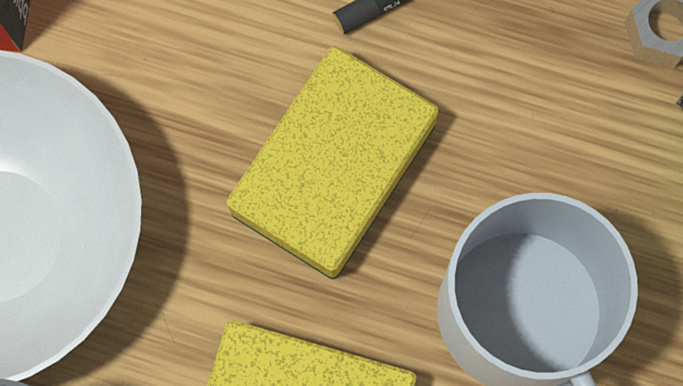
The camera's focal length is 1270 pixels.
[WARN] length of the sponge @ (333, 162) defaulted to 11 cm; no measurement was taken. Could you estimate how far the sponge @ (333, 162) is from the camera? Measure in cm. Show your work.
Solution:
Physical size ≈ 10.8 cm
Edge pixels: (277, 245), (387, 76)
Size in pixels = √((387 − 277)² + (245 − 76)²) = 202 px
Distance = focal length × physical size / size in pixels = 1270 × 10.8 / 202 = 67.9 cm
